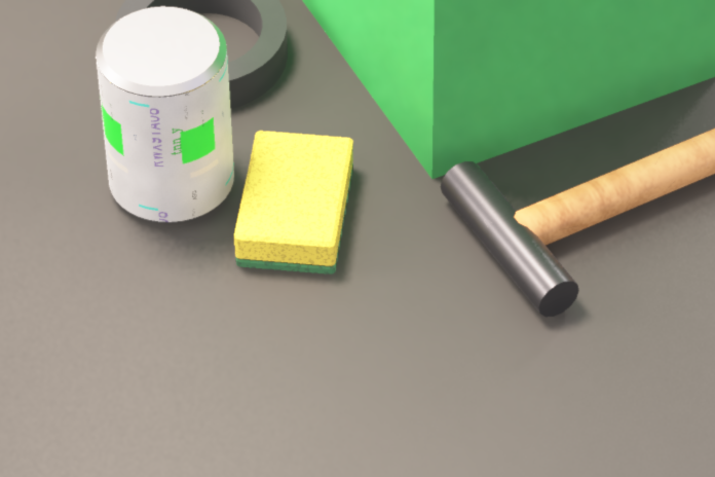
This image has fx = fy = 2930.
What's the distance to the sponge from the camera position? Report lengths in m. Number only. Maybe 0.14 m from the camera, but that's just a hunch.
1.69

